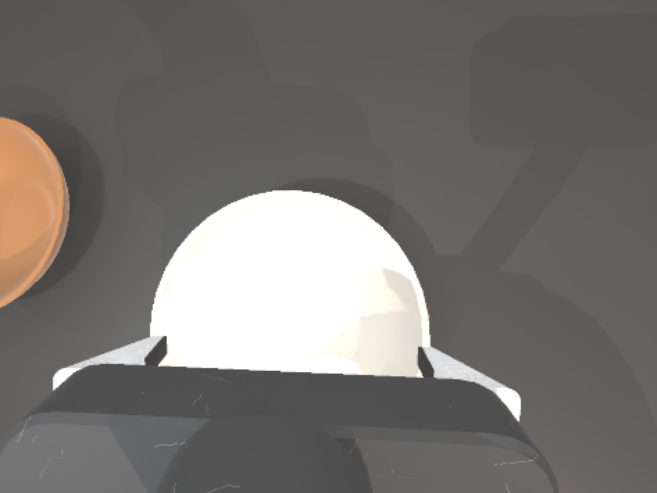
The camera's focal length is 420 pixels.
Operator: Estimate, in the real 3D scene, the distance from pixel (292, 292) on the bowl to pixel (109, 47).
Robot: Approx. 20.8 cm.
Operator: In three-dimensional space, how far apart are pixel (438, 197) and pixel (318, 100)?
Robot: Approx. 9.1 cm.
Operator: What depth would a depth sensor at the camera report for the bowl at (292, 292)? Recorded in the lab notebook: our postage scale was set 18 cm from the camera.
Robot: Approx. 23 cm.
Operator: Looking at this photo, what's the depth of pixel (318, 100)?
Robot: Approx. 24.7 cm.
